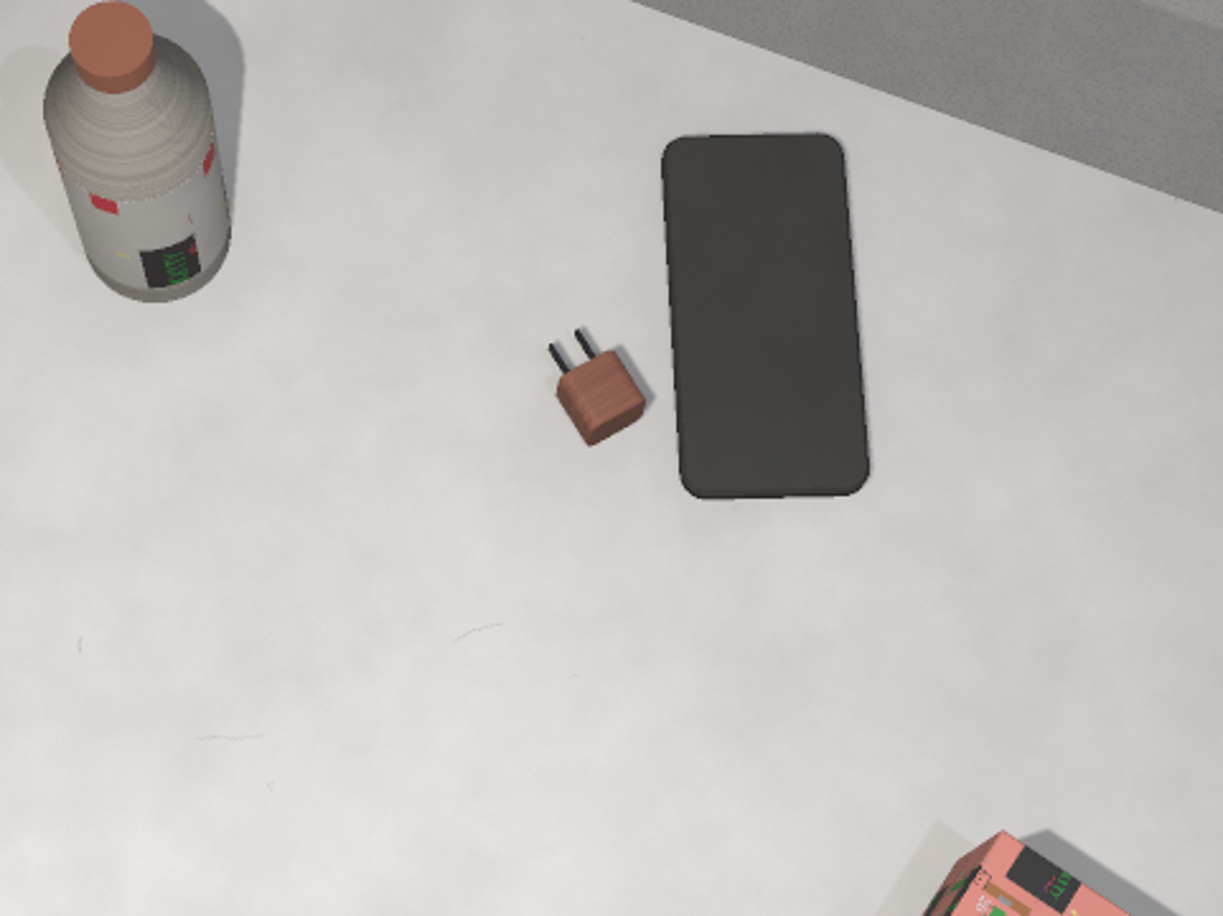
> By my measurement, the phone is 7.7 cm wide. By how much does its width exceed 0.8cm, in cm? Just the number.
6.9
